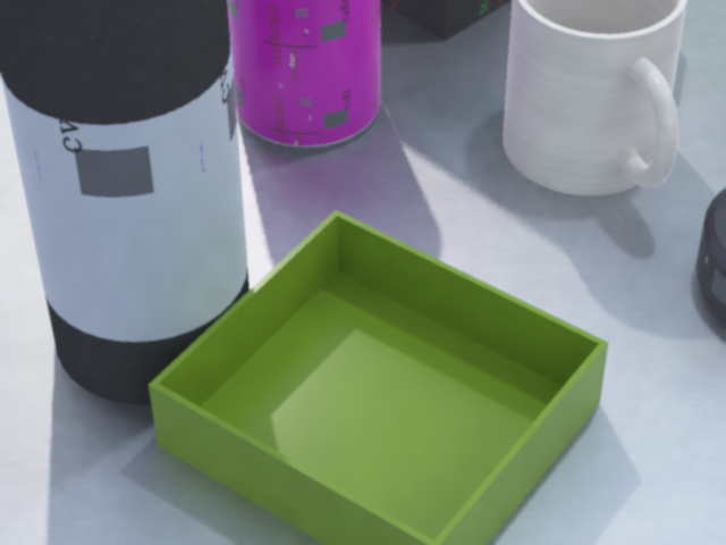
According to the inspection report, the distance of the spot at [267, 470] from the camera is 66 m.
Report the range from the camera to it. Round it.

It looks closer to 66 cm, so I'd double-check that 66 m.

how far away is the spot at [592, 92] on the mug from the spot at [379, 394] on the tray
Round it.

~17 cm

